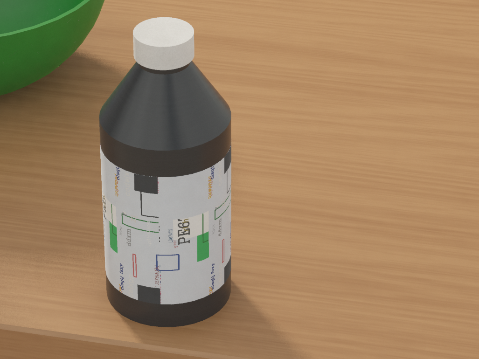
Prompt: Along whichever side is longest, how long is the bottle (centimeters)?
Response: 16.5

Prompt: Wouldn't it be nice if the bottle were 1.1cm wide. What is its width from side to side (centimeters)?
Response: 6.6

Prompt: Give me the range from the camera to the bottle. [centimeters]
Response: 94.9

